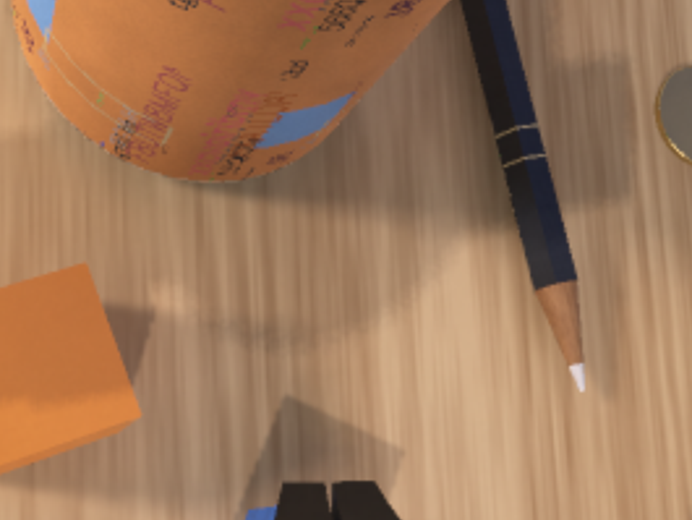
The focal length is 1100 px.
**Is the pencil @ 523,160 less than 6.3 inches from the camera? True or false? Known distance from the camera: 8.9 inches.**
false

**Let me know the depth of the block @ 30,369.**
around 6.5 inches

